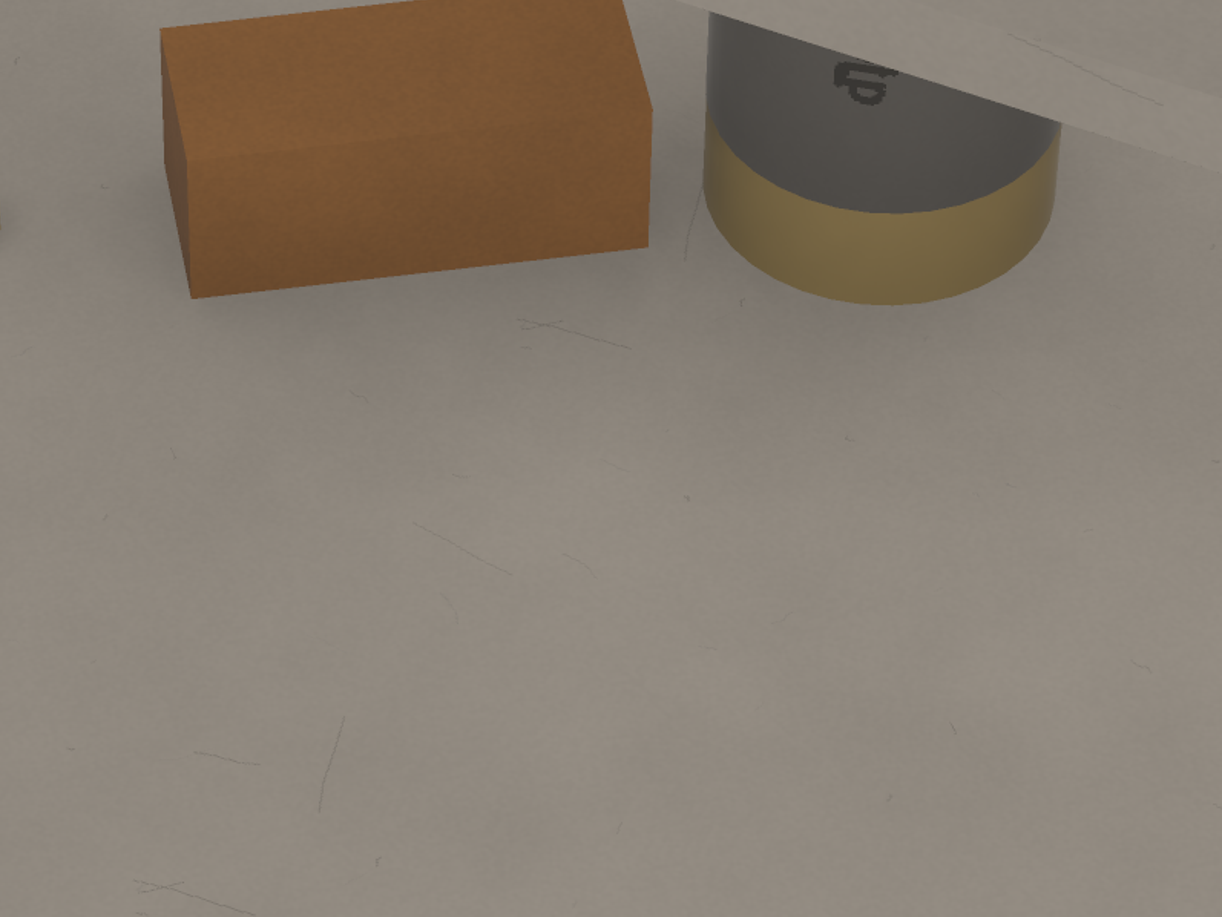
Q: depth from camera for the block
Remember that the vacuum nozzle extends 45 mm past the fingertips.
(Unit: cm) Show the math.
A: True span ~ 5.8 cm
Edges: (164, 165), (652, 110)
Span in pixels = sqrt((652 - 164)**2 + (165 - 110)**2) = 491 px
Focal length ~ 6790 px
Depth = focal length * true span / span in pixels = 6790 * 5.8 / 491 = 80.2 cm
